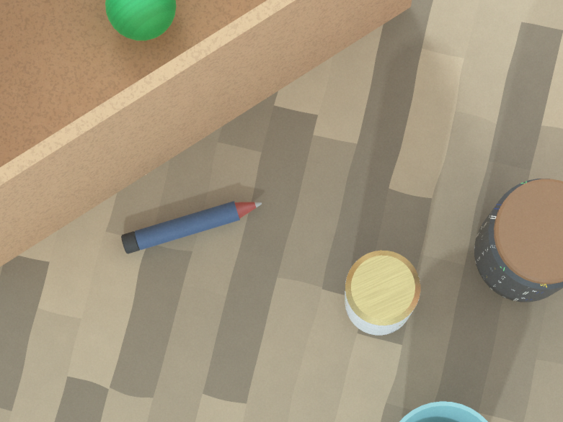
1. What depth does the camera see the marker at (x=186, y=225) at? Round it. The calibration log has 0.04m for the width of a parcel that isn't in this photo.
Roughly 1.19m.
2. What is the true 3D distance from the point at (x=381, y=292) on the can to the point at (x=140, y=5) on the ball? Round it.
Roughly 0.3m.
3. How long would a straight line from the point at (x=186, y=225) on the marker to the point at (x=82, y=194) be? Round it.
Roughly 0.09m.
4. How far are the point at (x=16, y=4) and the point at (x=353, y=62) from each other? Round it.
Roughly 0.28m.
